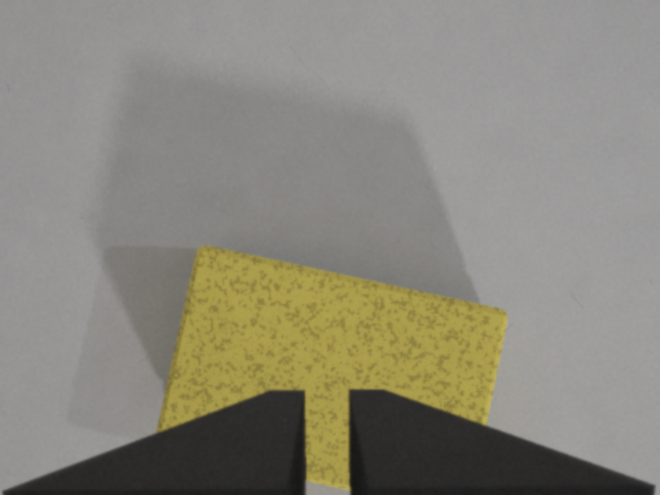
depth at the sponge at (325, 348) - 7.4 inches
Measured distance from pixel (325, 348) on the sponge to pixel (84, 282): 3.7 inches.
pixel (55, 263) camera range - 8.5 inches
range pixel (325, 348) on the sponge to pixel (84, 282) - 3.7 inches
